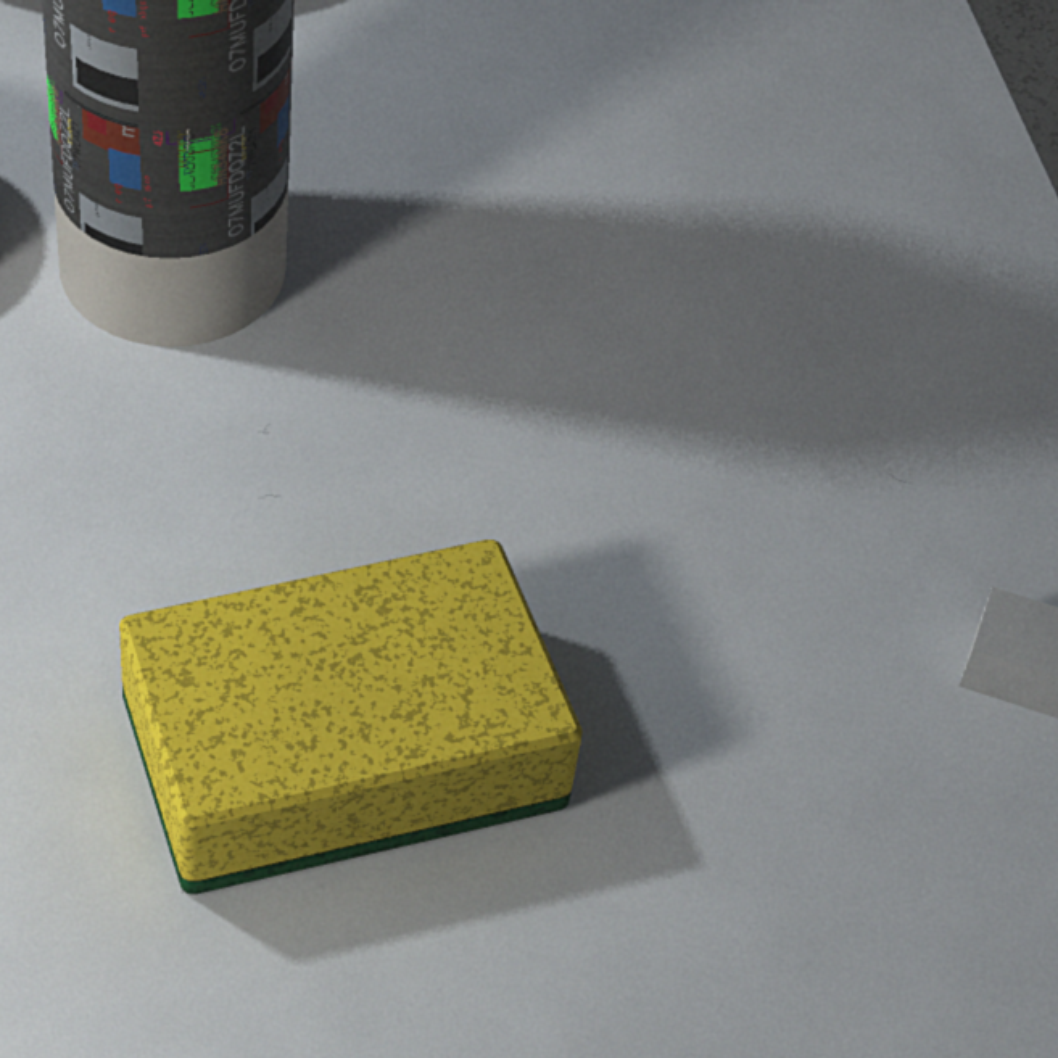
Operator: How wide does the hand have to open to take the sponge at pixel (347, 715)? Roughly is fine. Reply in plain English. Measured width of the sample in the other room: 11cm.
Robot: The sponge at pixel (347, 715) has a width of 8cm.
